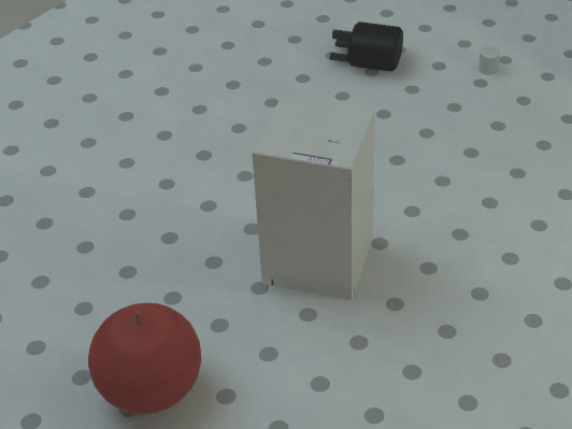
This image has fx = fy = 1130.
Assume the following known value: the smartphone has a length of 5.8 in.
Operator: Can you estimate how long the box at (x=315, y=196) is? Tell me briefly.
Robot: Along its longest axis, the box at (x=315, y=196) measures 5.5 in.
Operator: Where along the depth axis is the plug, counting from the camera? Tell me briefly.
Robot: Seen from the camera, the plug lies at a depth of 39.9 in.
